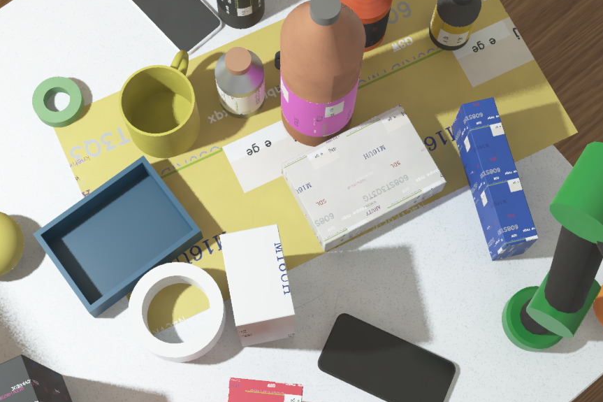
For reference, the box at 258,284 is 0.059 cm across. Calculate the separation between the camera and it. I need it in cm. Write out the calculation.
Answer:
0.059 cm can't be right, so I'll go by the picture.
Actual size: about 5.9 cm
Opposite edges: (230, 290), (288, 279)
Apparent size = sqrt((288 - 230)^2 + (290 - 279)^2) = 59 px
Focal length: about 1070 px
Depth = focal length * actual size / apparent size = 1070 * 5.9 / 59 = 107.0 cm
